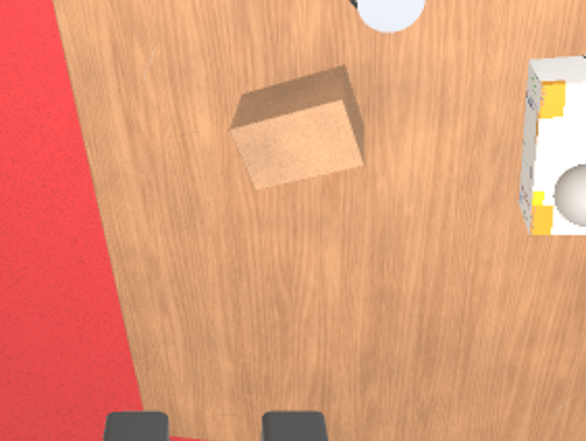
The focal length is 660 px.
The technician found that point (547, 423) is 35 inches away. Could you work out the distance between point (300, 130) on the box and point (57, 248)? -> around 79 inches
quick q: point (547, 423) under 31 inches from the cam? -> no
